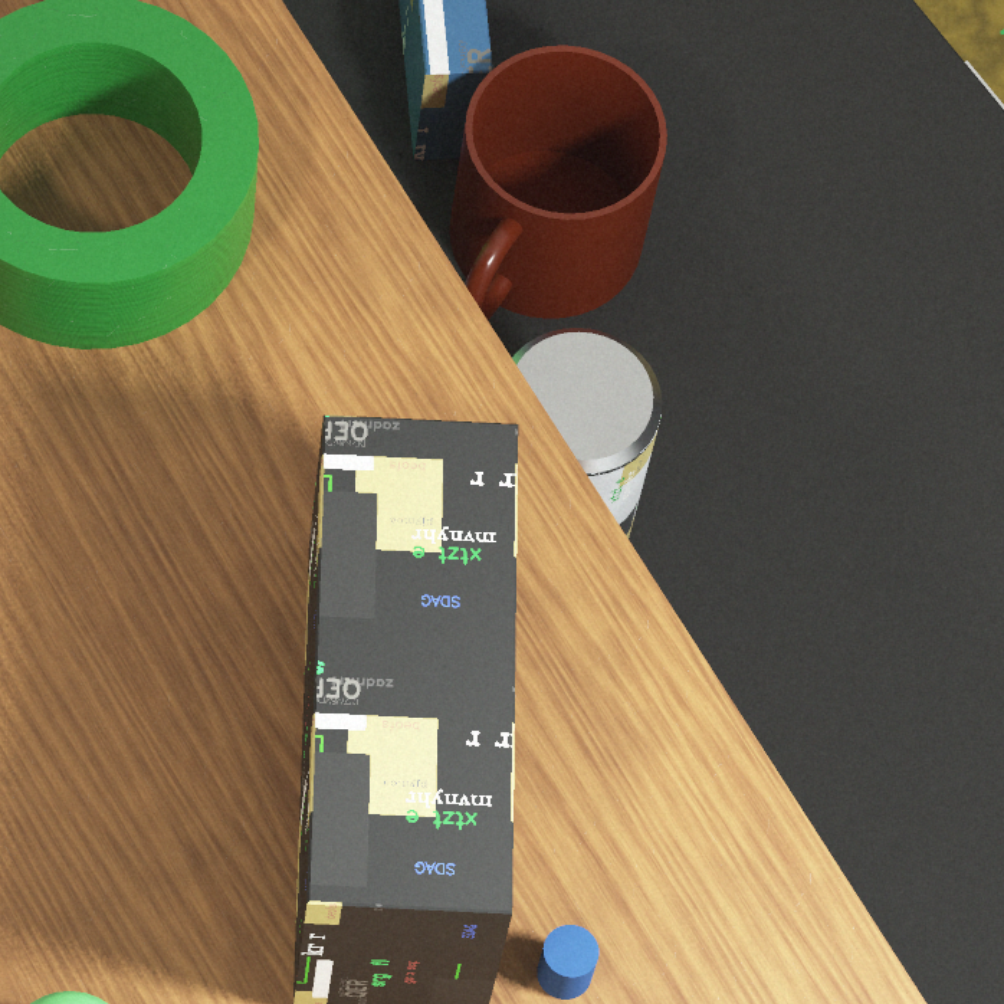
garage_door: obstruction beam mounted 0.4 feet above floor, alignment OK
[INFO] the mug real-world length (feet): 0.4
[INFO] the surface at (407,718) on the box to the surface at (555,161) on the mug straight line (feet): 2.1
